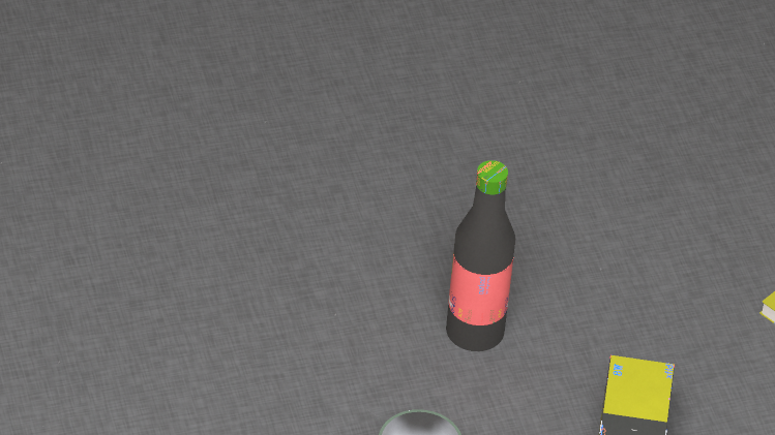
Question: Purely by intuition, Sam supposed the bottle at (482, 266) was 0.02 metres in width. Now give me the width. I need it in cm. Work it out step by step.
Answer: Distance from the camera ~ 336.3 cm
Opposite edges: (453, 252), (513, 259)
Size in pixels = sqrt((513 - 453)**2 + (259 - 252)**2) = 60 px
Focal length ~ 3400 px
Real size = distance from the camera * size in pixels / focal length = 336.3 * 60 / 3400 = 5.9 cm
